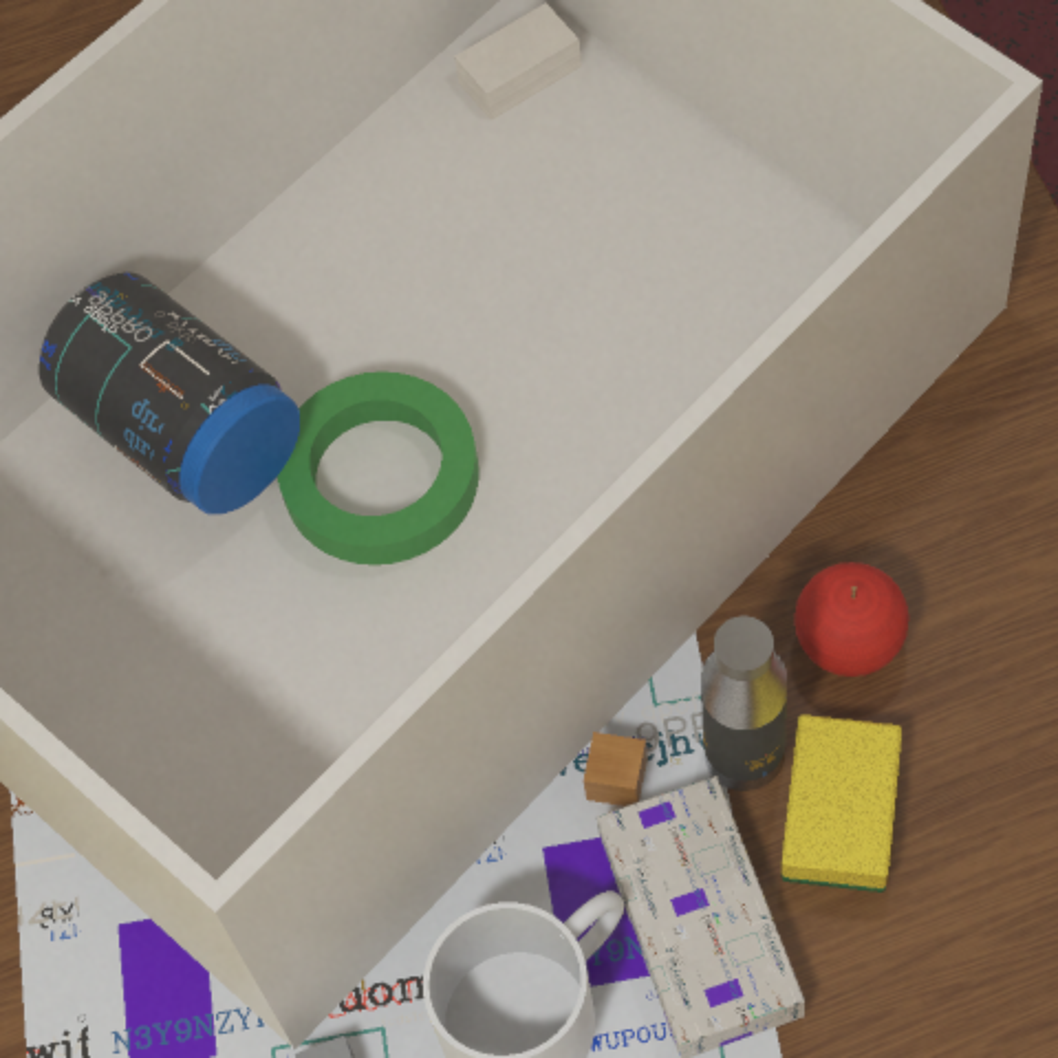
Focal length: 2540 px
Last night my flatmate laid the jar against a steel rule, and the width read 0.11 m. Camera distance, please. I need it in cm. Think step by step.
Real span = 11.0 cm (your figure)
Edges: (122, 453), (215, 333)
Span in pixels = sqrt((215 - 122)^2 + (453 - 333)^2) = 152 px
Depth = focal length * real span / span in pixels = 2540 * 11.0 / 152 = 183.8 cm
